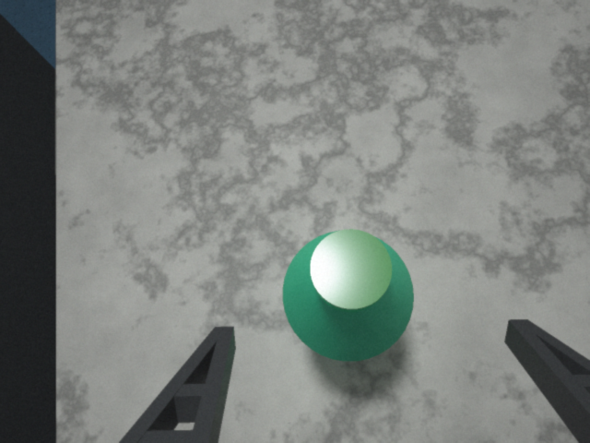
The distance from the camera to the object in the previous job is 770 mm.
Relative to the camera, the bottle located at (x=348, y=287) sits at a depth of 153 mm.
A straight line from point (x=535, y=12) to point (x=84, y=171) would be 497 mm long.
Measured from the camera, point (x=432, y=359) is 345 mm away.
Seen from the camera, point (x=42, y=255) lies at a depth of 776 mm.
